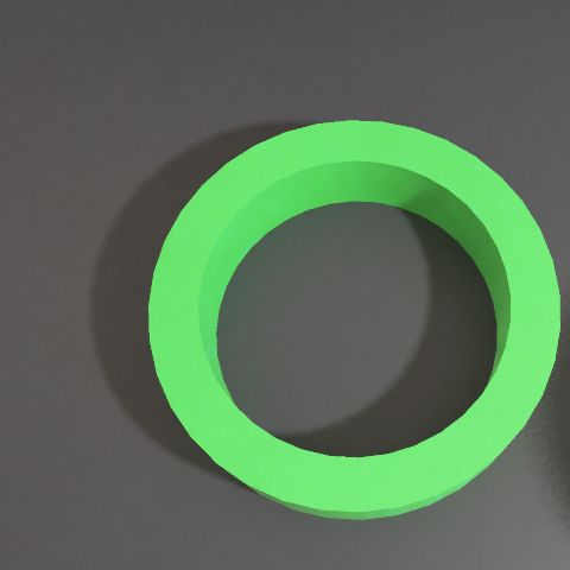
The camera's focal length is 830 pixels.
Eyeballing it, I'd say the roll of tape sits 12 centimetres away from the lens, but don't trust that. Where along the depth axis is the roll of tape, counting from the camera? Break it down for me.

Real size ≈ 9.9 cm
Opposite edges: (212, 458), (497, 173)
Apparent size = sqrt((497 - 212)^2 + (458 - 173)^2) = 403 px
Distance = focal length * real size / apparent size = 830 * 9.9 / 403 = 20.4 cm
